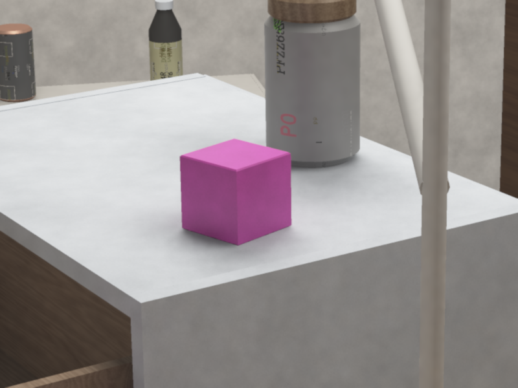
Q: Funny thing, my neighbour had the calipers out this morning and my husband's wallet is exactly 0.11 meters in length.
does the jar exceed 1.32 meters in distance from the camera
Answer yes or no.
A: no
